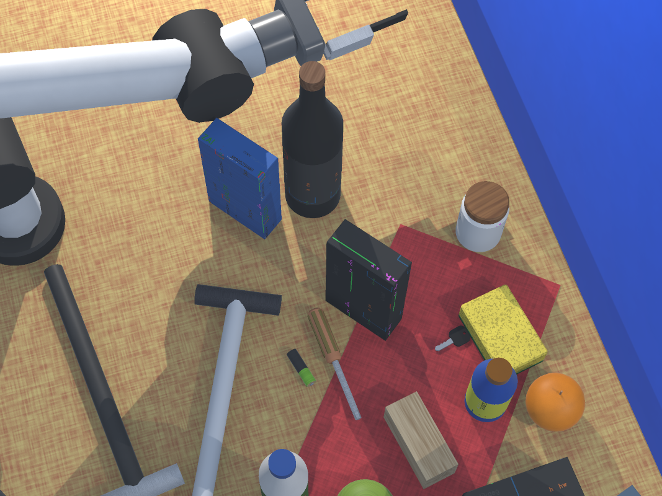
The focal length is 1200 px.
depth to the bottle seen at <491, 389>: 1.42 m
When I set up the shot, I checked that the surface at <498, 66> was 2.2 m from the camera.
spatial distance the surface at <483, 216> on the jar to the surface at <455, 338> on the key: 0.16 m
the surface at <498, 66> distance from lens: 2.2 m
